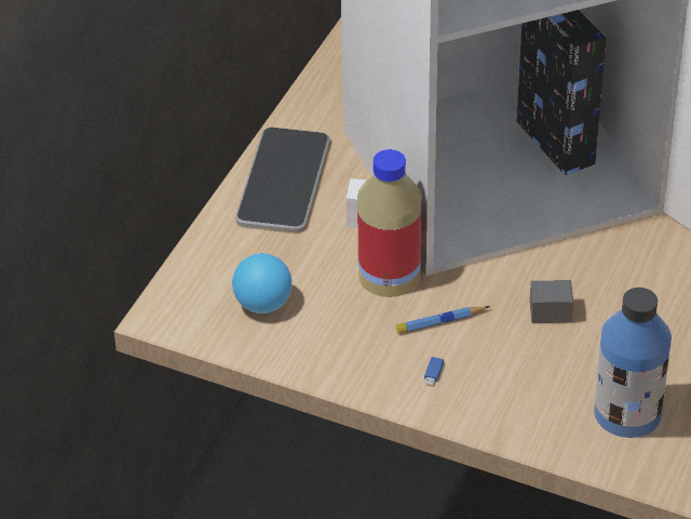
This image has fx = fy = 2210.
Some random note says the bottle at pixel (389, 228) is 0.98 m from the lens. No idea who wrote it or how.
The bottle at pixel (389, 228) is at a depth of 2.05 m.
